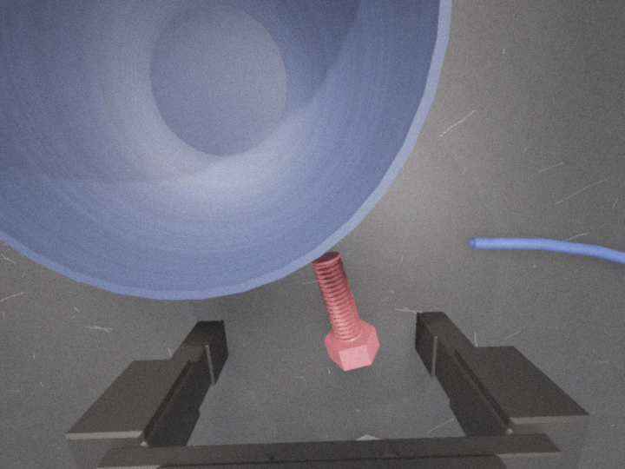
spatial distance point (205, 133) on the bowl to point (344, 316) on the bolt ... 0.12 m
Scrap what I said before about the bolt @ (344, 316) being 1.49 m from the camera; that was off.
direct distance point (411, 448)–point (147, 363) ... 0.1 m
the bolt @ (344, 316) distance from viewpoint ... 0.14 m
